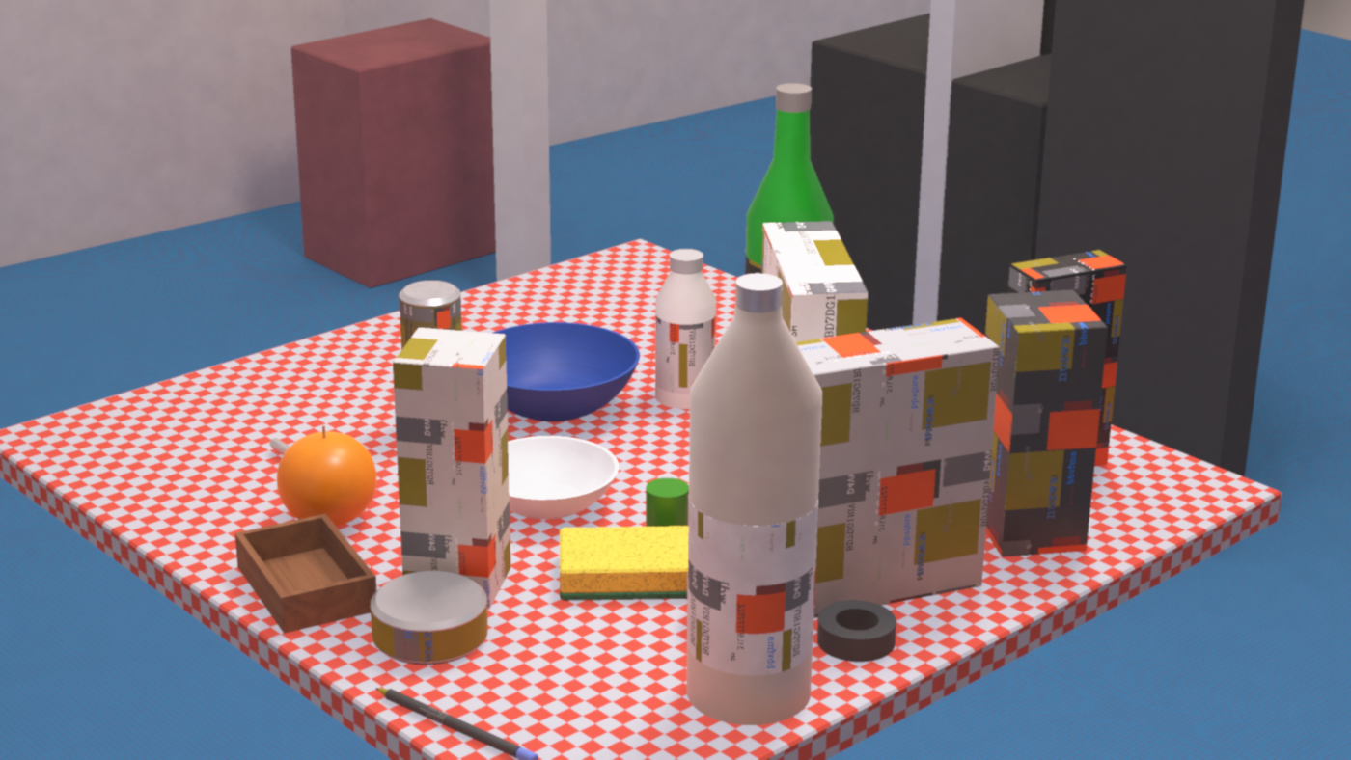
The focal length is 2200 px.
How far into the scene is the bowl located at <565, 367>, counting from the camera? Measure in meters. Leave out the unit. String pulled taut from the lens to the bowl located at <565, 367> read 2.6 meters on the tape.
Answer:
2.6
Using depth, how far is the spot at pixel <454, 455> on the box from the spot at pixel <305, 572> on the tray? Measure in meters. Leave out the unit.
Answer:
0.23
